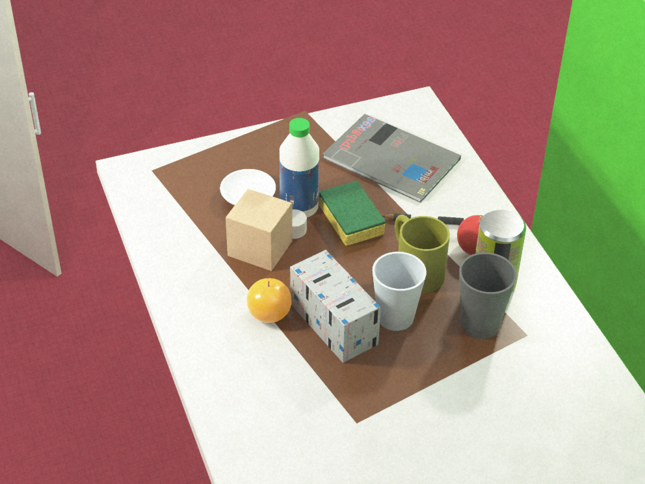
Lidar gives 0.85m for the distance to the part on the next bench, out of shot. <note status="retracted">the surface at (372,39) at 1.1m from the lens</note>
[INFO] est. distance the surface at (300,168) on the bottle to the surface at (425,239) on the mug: 0.22m.
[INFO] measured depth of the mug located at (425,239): 1.87m.
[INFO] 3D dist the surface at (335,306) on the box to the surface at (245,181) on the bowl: 0.37m.
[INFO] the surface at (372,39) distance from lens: 3.71m.
